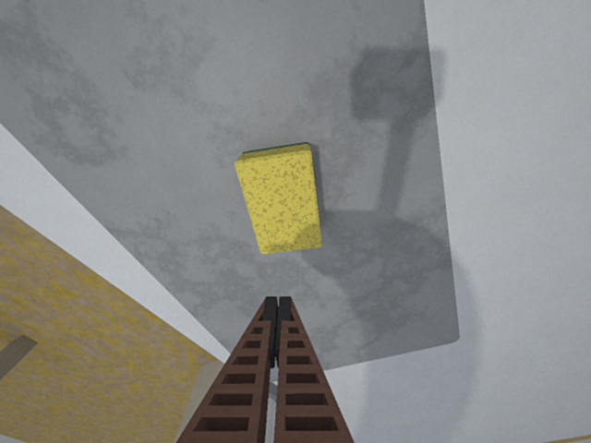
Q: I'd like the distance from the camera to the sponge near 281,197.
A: 18.8cm
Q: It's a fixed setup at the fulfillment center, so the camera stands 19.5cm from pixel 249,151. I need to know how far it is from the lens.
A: 19.5cm
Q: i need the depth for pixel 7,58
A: 16.7cm
